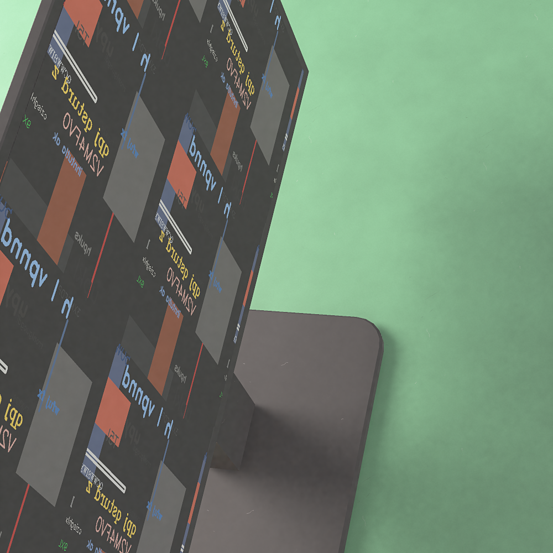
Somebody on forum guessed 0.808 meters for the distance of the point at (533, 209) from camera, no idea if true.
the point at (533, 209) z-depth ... 1.088 meters.
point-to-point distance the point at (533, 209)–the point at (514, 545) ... 0.277 meters.
